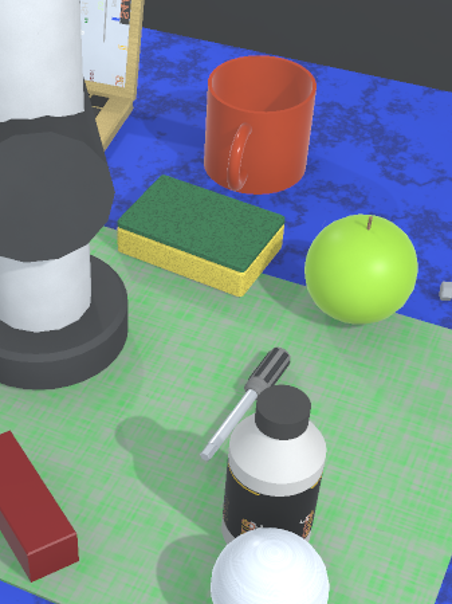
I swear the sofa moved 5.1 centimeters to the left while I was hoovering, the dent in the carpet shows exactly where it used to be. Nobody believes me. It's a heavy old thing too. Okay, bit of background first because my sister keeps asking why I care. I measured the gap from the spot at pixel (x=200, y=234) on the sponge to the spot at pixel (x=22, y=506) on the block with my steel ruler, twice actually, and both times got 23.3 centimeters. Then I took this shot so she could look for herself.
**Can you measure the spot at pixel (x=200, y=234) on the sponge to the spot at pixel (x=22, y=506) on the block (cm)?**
23.3

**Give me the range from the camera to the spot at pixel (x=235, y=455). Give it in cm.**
50.8

